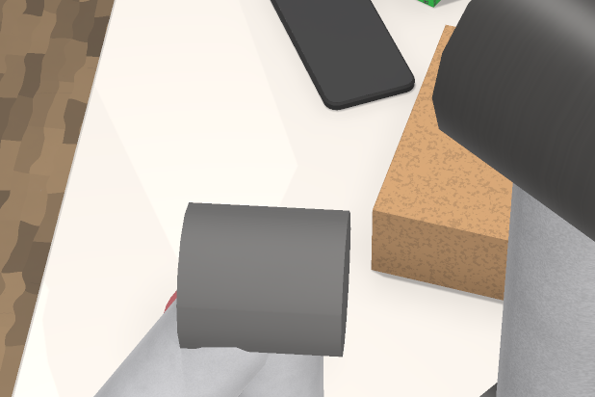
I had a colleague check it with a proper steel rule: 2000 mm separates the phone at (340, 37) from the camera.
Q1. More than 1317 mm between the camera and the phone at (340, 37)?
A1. yes

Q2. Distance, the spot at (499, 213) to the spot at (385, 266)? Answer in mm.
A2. Taking depth into account, the spot at (499, 213) and the spot at (385, 266) are 120 mm apart.

